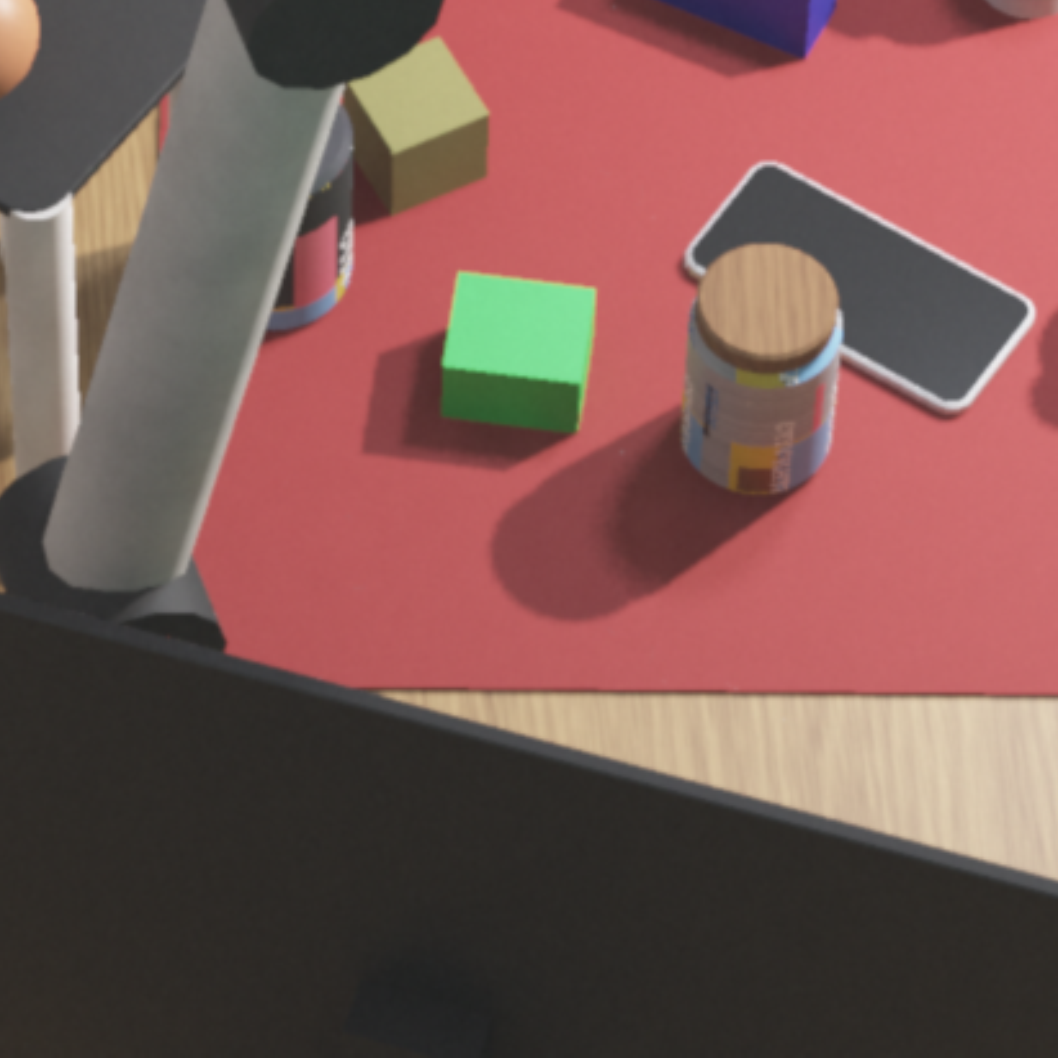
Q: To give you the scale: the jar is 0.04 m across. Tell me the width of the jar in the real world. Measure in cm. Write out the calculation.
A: Physical size = 4.0 cm, as given
There's nothing to calculate: the width is 4.0 cm.
